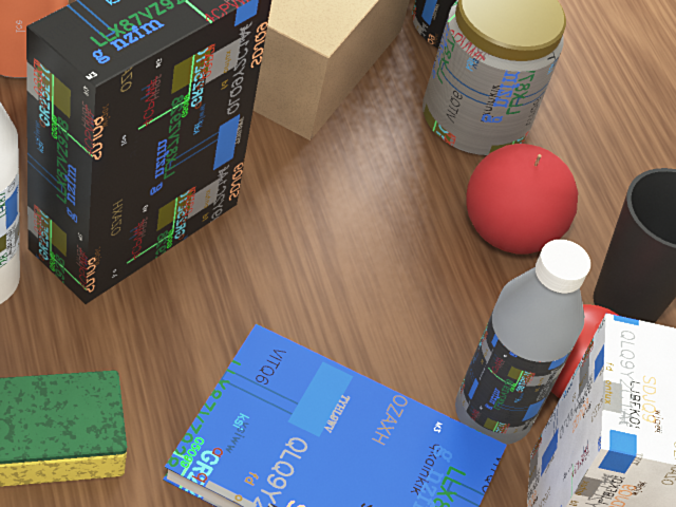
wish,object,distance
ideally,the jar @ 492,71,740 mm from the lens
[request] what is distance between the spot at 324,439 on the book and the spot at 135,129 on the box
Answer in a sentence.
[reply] The straight-line distance between the spot at 324,439 on the book and the spot at 135,129 on the box is 232 mm.
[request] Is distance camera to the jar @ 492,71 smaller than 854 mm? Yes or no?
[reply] No
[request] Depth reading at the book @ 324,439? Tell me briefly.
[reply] The camera is separated from the book @ 324,439 by 919 mm.
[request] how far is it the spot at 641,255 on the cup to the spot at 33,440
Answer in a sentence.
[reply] Going straight from the spot at 641,255 on the cup to the spot at 33,440 covers 418 mm.
